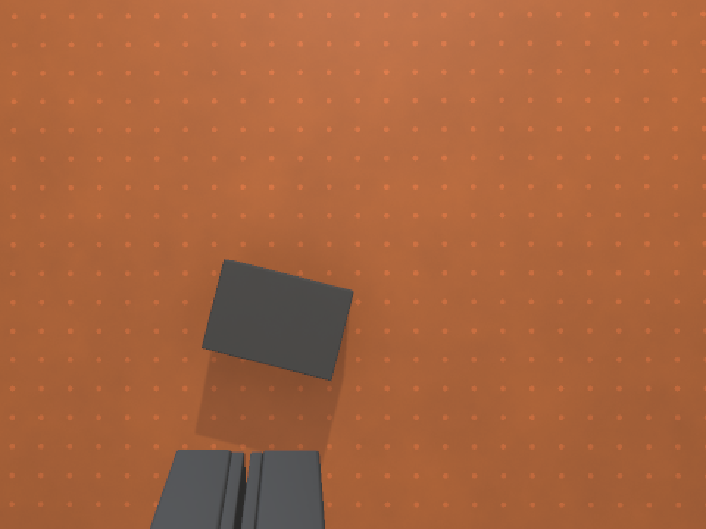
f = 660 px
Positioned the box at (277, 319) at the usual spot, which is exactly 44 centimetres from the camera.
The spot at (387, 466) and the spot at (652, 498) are 20 centimetres apart.
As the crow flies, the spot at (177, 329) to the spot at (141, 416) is 7 centimetres.
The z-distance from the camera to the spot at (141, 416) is 48 centimetres.
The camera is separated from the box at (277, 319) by 44 centimetres.
